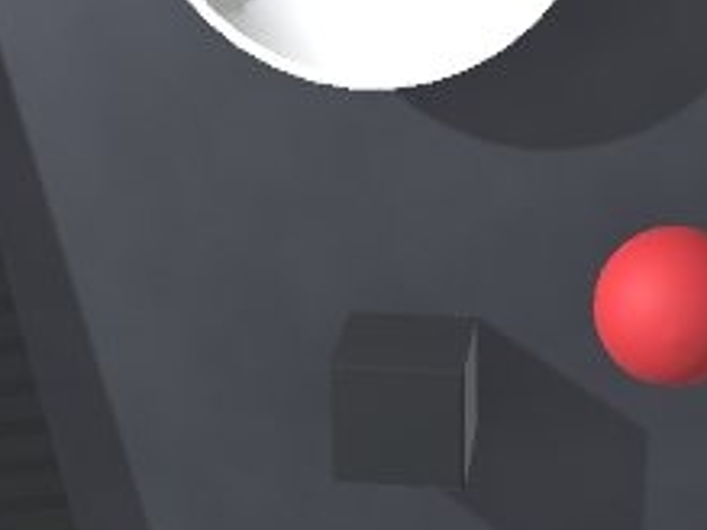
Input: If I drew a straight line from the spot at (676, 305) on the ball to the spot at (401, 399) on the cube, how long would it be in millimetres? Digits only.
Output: 79
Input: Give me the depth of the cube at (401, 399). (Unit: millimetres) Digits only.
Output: 429
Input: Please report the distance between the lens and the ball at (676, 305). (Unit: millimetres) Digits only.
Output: 403
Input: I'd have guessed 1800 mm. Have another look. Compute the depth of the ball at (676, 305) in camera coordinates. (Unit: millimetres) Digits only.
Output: 403
